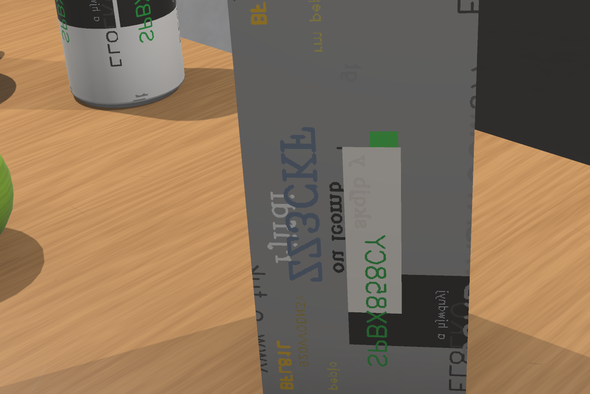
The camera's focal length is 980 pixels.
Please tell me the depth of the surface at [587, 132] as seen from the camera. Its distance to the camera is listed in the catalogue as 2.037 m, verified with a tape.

2.037 m

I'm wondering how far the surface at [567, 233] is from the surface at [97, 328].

around 0.188 m

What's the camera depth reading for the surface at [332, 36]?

around 0.245 m

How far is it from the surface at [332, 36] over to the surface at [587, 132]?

around 1.891 m

